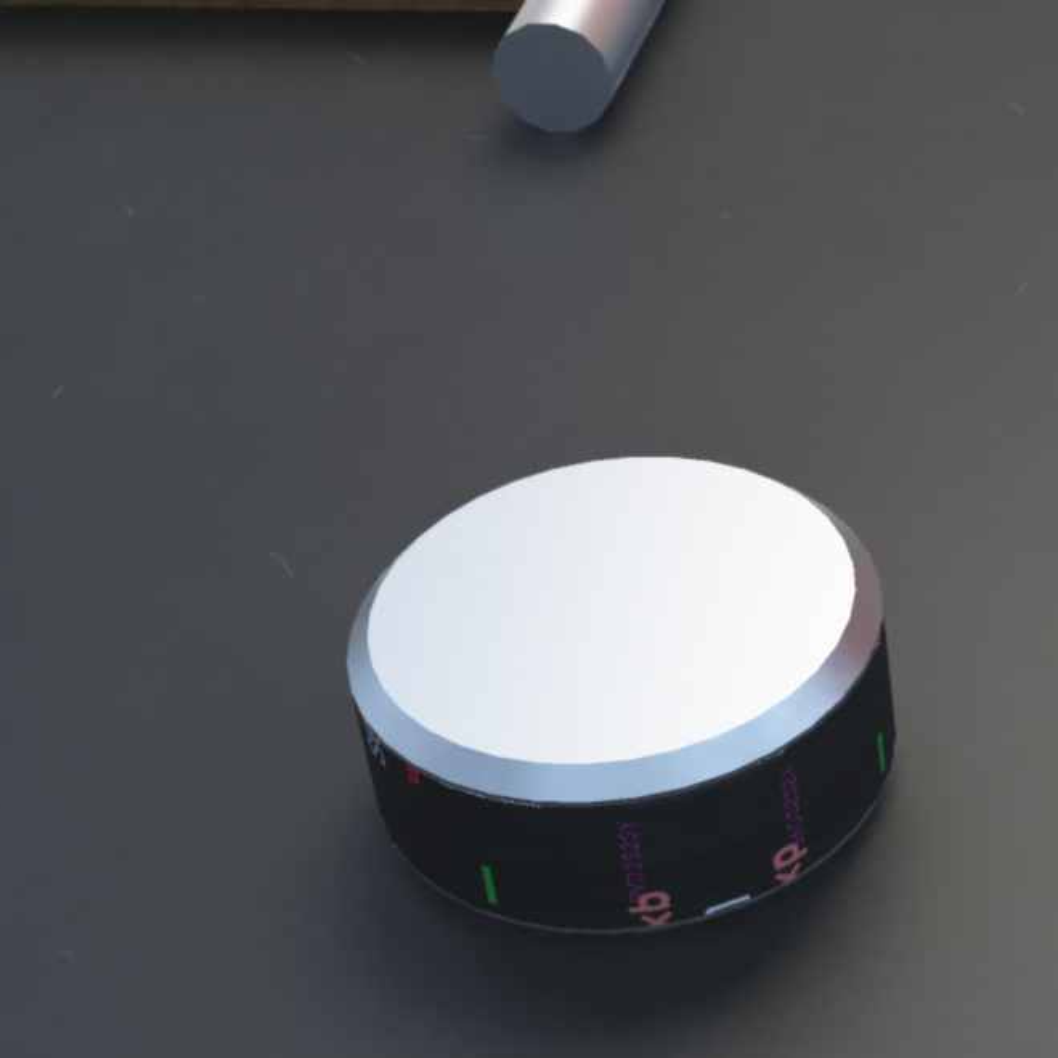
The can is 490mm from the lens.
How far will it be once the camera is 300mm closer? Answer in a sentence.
Going by the figure you gave, it's 190mm.
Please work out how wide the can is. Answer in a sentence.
The true width of the can is 84mm.
